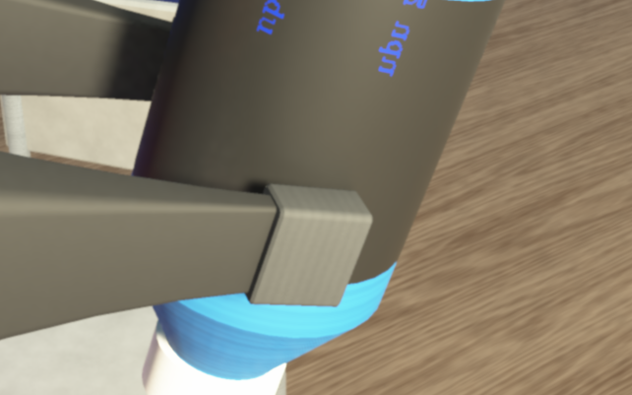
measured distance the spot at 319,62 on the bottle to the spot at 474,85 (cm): 311
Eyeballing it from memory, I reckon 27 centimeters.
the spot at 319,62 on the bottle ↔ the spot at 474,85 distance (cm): 311
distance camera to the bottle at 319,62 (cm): 18
